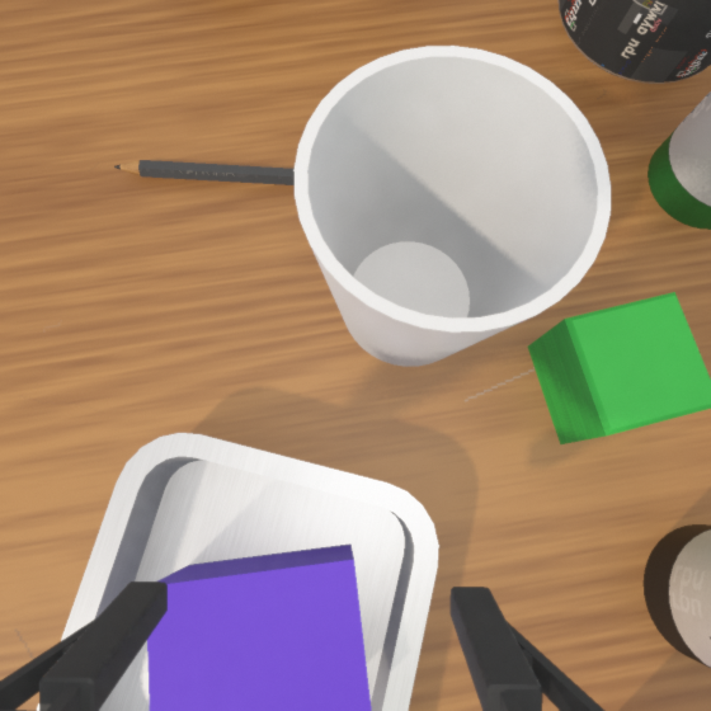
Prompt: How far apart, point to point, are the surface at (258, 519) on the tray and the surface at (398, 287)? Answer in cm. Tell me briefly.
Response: roughly 9.5 cm

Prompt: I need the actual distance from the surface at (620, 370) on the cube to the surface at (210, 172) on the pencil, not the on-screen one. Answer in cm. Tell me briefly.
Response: Roughly 16 cm in a straight line.

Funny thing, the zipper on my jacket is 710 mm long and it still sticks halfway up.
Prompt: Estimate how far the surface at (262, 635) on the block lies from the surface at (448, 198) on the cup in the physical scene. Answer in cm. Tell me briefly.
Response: Around 14 cm, point to point.

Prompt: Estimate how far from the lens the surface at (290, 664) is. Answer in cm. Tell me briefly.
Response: The camera is 13.5 cm from the surface at (290, 664).

